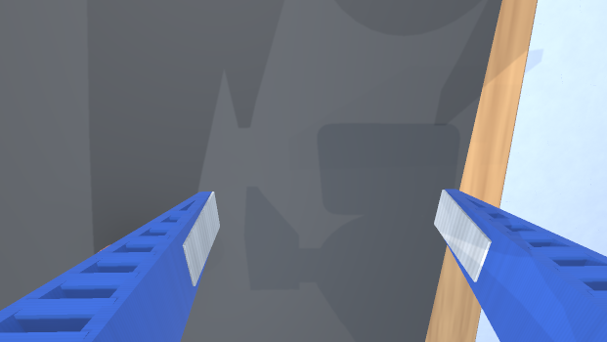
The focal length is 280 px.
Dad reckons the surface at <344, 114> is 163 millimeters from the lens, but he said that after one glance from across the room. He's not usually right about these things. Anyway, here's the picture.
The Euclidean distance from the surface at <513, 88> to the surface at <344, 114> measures 80 millimeters.
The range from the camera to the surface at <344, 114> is 132 millimeters.
